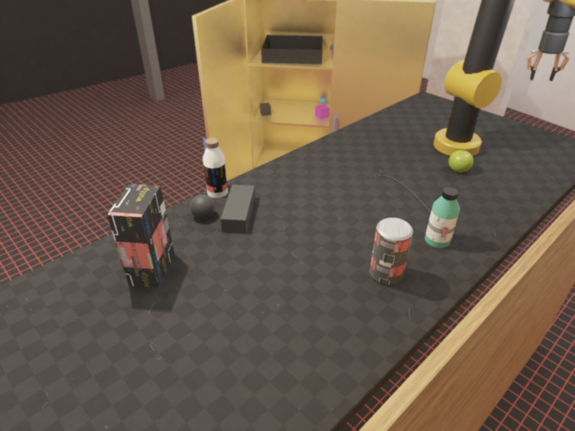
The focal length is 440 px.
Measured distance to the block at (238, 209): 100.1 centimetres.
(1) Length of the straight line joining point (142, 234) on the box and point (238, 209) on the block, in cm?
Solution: 27.2 cm
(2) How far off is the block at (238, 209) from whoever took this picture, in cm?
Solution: 100.1 cm
